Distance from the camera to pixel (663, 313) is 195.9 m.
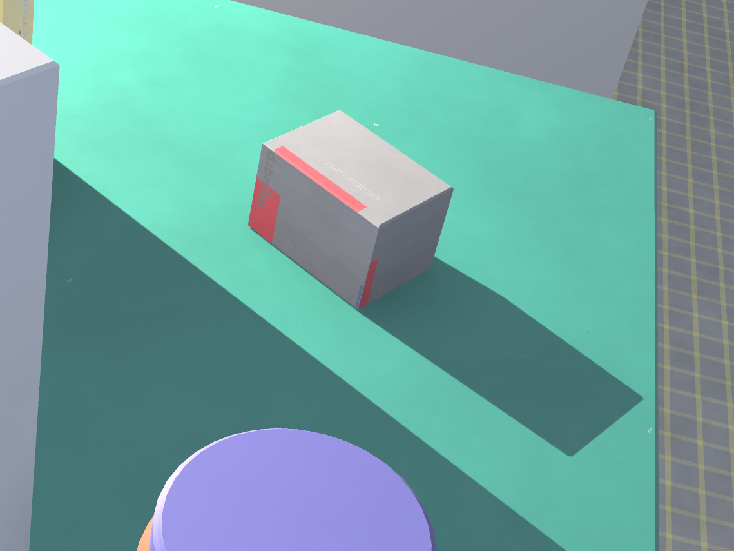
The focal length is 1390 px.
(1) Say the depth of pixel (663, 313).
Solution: Roughly 195.9 cm. The 195.9 m figure must have the wrong number or unit.
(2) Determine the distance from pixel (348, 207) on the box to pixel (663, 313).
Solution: They're about 148.6 cm apart.
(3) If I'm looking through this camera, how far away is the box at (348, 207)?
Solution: Close to 53.8 cm.
